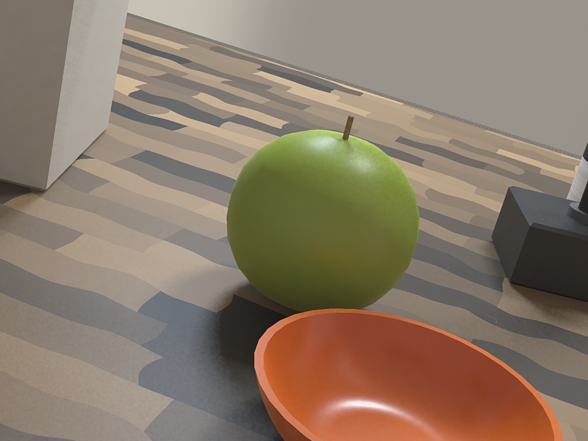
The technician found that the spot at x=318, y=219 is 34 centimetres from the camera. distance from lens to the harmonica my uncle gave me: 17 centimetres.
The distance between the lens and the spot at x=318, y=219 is 34 centimetres.
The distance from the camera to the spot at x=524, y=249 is 46 centimetres.
